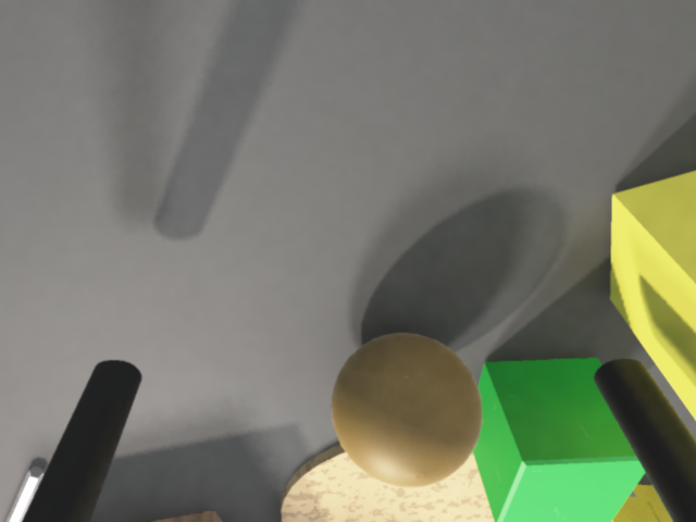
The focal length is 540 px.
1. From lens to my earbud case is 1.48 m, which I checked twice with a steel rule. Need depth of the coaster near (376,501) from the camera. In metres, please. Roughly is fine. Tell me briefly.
0.21 m.
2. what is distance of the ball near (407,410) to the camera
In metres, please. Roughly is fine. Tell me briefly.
Maybe 0.13 m.
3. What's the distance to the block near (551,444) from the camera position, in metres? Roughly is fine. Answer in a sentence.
The camera is 0.15 m from the block near (551,444).
